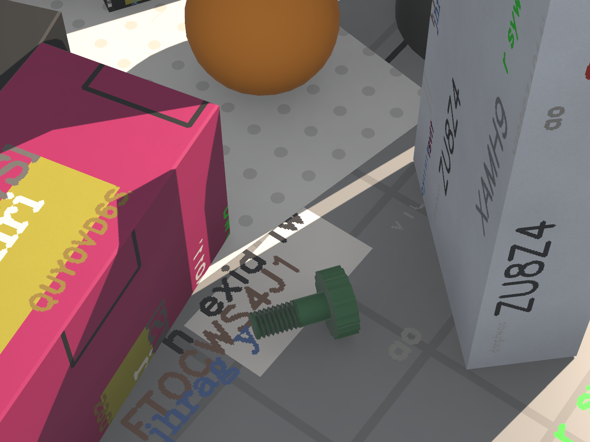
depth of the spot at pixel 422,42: 47.2 cm
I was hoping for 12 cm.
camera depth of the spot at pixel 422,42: 47.2 cm
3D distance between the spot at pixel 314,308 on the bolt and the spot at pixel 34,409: 10.5 cm
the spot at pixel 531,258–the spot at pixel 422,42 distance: 15.6 cm
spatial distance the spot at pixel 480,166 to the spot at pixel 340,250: 9.4 cm
